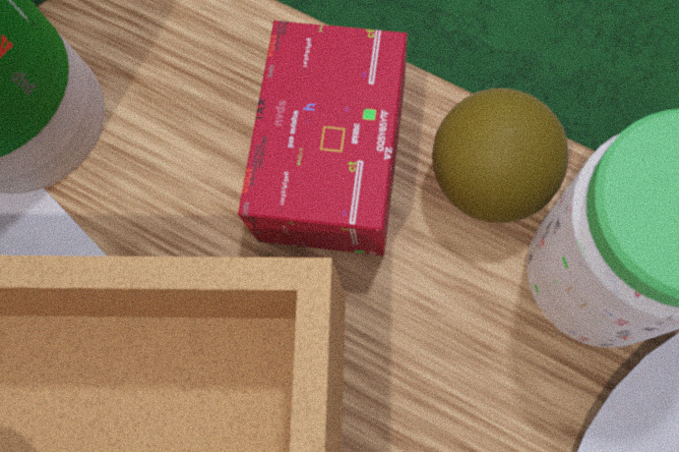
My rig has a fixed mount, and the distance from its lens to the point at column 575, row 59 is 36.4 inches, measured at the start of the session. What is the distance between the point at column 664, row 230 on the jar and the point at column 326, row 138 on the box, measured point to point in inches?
4.2
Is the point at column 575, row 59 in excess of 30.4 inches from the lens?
yes
